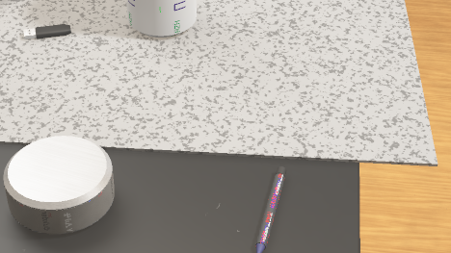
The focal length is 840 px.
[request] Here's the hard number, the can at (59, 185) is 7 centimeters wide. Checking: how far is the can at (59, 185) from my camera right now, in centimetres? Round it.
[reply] approximately 55 centimeters
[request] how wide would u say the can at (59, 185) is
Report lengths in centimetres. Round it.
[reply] 7 centimeters
